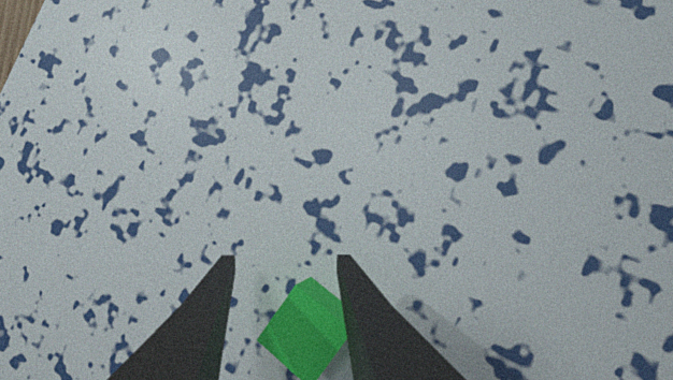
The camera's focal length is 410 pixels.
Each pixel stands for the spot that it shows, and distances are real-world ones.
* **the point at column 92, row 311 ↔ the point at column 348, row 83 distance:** 16.3 cm
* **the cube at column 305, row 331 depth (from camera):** 15 cm
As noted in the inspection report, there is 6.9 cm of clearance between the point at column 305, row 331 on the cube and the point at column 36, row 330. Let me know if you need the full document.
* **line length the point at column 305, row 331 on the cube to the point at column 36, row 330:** 6.9 cm
